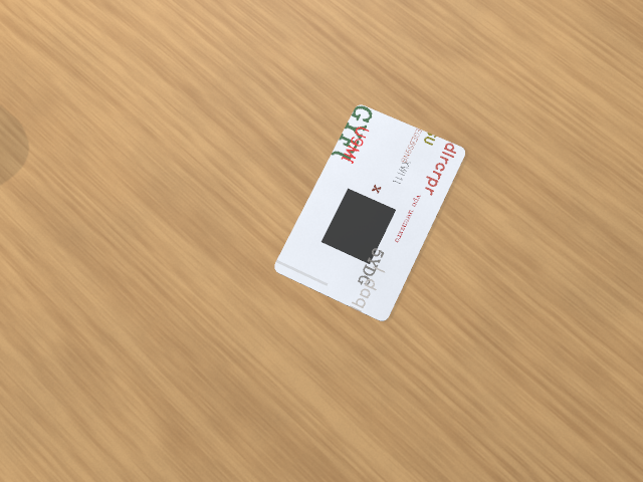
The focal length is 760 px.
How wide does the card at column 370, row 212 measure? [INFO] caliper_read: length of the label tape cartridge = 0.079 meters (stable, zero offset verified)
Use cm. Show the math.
Depth ≈ 33.1 cm
Edge pixels: (315, 184), (426, 236)
Span in pixels = √((426 − 315)² + (236 − 184)²) = 123 px
True span = depth × span in pixels / focal length = 33.1 × 123 / 760 = 5.4 cm
